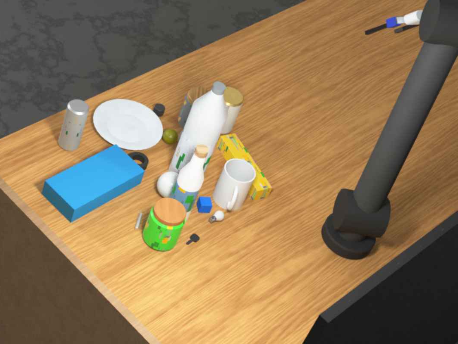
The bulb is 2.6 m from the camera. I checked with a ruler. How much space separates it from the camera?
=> 2.6 m.
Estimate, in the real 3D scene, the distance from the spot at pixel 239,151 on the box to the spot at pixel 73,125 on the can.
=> 0.44 m.
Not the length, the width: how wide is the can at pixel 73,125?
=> 0.05 m.
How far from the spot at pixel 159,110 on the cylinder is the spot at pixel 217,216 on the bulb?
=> 0.36 m.
